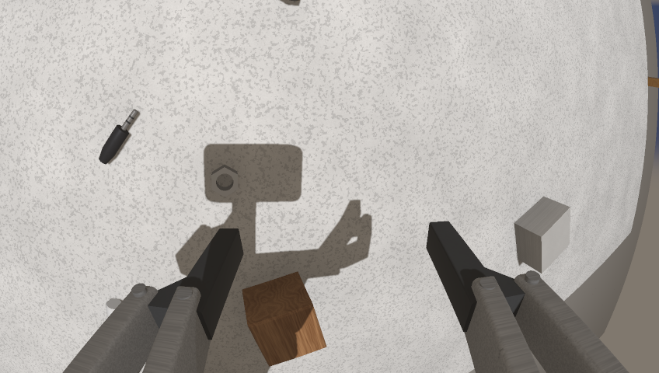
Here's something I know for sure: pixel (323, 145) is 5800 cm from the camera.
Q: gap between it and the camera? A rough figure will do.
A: It looks closer to 20 cm, so I'd double-check that 5800 cm.
